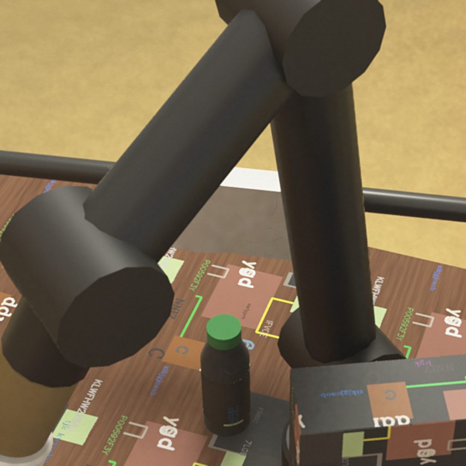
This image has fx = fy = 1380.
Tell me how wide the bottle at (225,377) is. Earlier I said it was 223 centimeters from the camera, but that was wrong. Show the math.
Distance ~ 121.0 cm
Opposite edges: (201, 375), (249, 374)
Apparent size = sqrt((249 - 201)**2 + (375 - 374)**2) = 48 px
Physical size = distance * apparent size / focal length = 121.0 * 48 / 1380 = 4.2 cm
